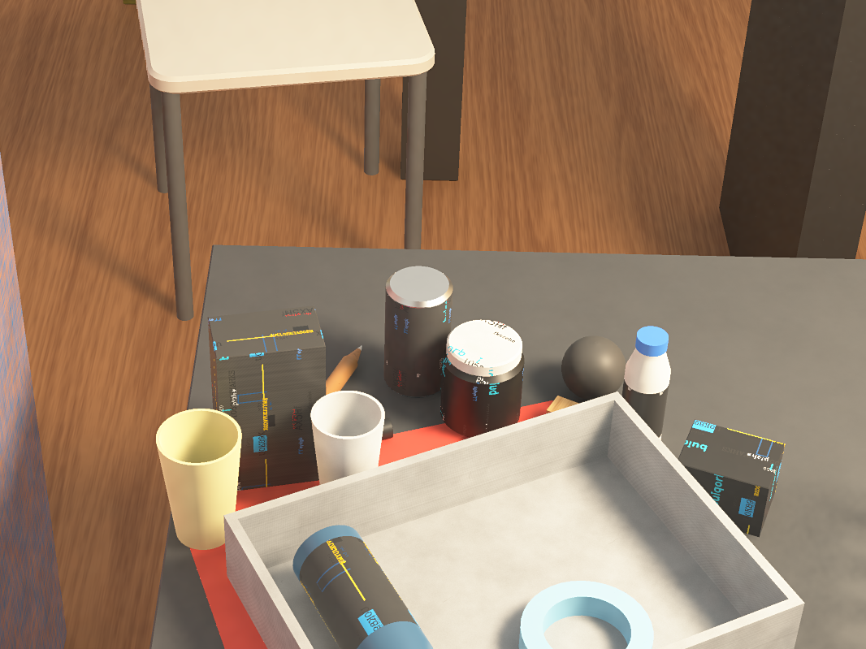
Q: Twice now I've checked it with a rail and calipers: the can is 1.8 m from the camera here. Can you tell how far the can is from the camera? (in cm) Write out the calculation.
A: Depth ≈ 180.0 cm (from the question)
There's nothing to calculate: the depth is 180.0 cm.
